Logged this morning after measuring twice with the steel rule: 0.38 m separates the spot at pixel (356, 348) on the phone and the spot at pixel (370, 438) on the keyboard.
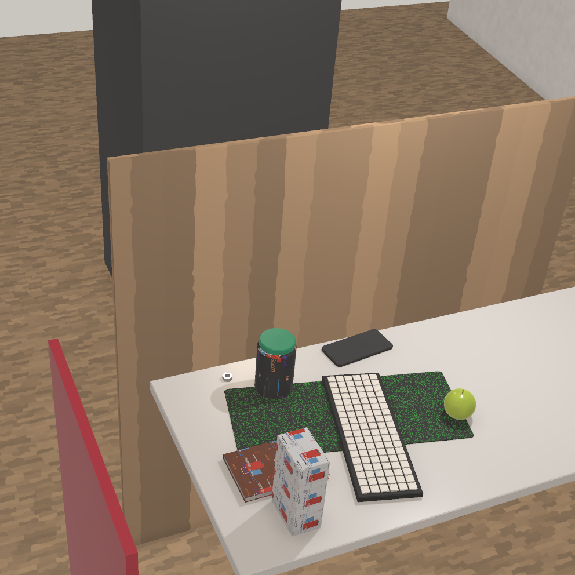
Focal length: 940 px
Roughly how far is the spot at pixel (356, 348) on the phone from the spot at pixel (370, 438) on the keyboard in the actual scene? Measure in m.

0.38 m

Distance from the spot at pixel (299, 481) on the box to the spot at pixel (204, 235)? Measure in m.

approximately 0.93 m

